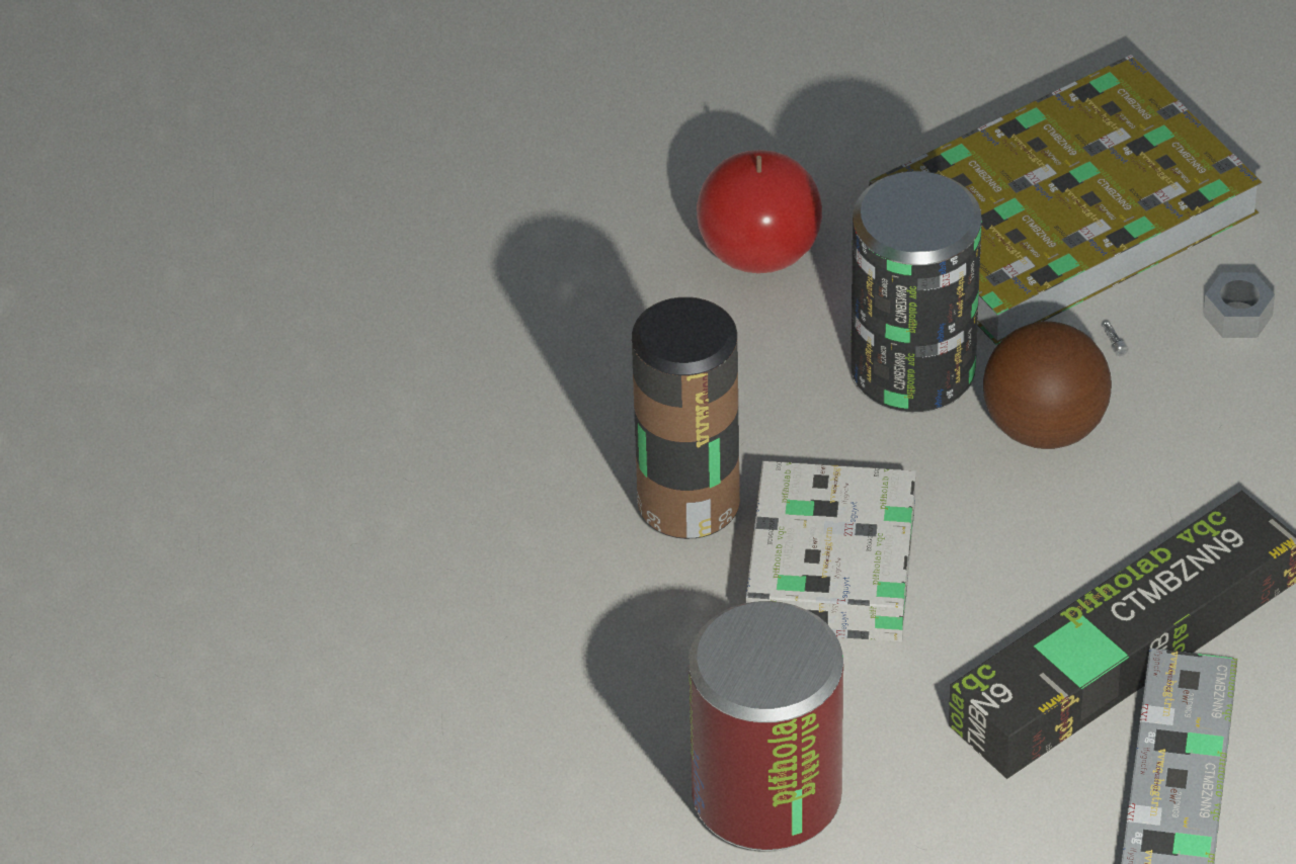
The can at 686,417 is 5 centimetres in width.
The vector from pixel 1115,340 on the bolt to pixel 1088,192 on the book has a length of 9 centimetres.
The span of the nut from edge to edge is 3 centimetres.
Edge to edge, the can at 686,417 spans 5 centimetres.
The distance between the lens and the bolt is 254 centimetres.
